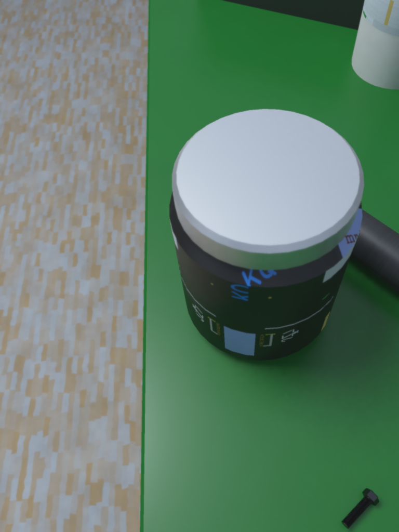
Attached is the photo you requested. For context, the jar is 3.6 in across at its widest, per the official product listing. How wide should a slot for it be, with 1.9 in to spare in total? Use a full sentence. Going by the figure you gave, it's 5.5 in.
